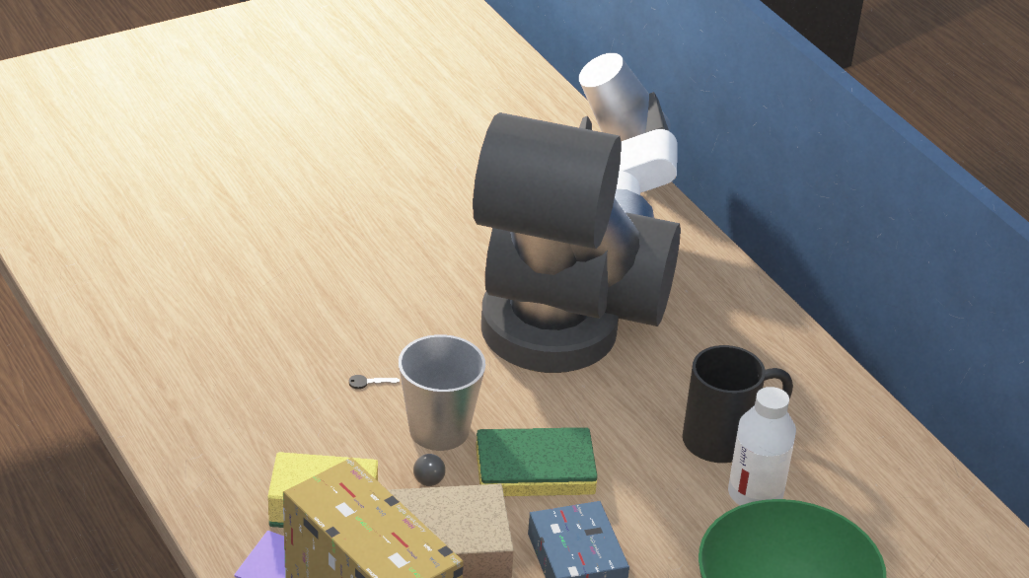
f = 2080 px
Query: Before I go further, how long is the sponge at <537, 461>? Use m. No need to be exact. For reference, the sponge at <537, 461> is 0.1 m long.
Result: 0.1 m.
